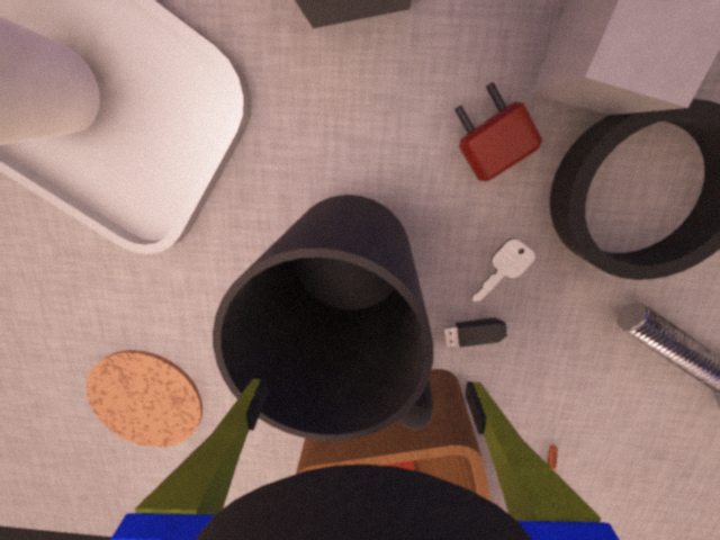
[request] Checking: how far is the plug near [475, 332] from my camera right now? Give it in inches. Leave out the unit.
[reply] 9.4
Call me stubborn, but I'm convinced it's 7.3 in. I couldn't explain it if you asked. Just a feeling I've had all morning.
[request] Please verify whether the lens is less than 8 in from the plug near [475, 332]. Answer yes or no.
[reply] No.
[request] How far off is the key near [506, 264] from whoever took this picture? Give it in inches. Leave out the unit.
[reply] 9
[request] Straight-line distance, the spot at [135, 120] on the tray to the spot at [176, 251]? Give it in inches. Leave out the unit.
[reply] 3.2
